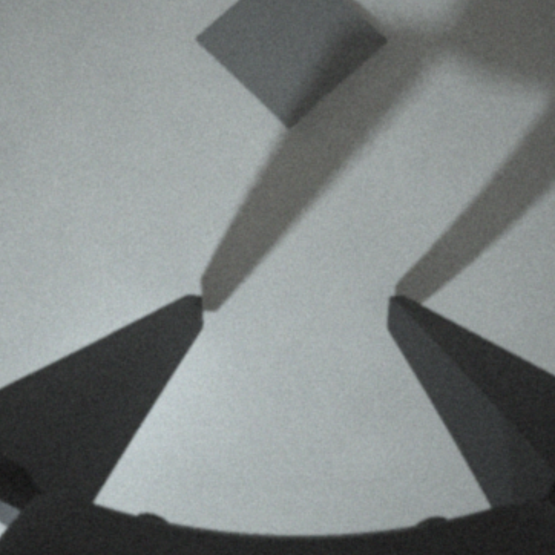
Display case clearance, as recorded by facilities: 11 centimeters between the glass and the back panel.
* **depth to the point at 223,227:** 15.4 centimeters.
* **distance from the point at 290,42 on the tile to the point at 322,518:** 28.5 centimeters.
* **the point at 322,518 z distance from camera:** 20.3 centimeters.
